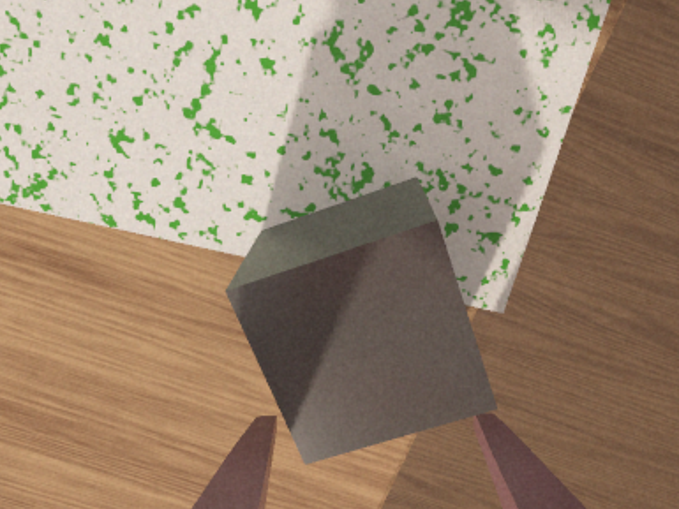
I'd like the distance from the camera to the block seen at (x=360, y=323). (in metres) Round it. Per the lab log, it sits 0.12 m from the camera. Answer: 0.12 m
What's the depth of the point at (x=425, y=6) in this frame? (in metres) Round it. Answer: around 0.14 m
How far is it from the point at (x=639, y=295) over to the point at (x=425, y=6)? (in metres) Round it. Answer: around 1.19 m
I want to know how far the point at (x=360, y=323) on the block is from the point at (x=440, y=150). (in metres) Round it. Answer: around 0.06 m
